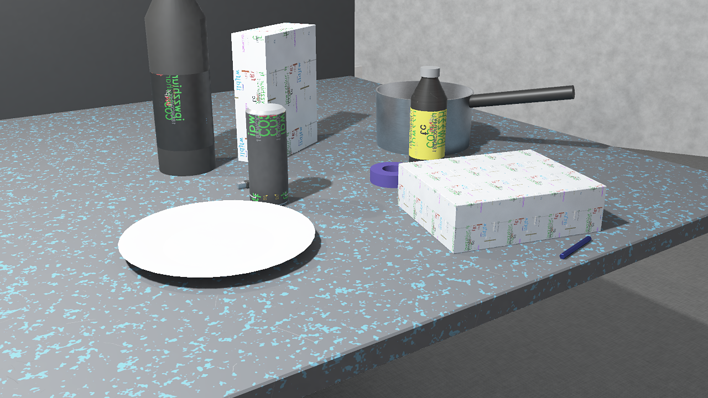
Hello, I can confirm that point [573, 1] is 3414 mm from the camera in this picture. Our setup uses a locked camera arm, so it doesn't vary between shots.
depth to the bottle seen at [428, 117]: 984 mm
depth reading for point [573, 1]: 3414 mm
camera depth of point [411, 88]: 1180 mm
